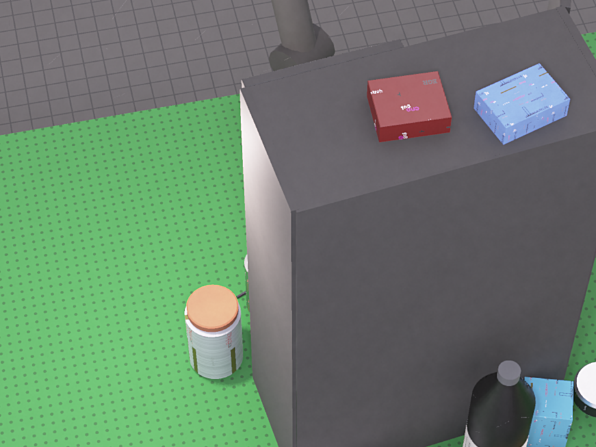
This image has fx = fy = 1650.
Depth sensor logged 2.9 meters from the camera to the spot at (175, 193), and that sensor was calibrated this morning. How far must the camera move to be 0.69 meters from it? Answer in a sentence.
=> It works out to 2.21 meters.
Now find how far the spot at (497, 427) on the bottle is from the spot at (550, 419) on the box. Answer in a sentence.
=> I get 0.17 meters.
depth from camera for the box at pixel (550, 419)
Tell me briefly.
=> 2.49 meters.
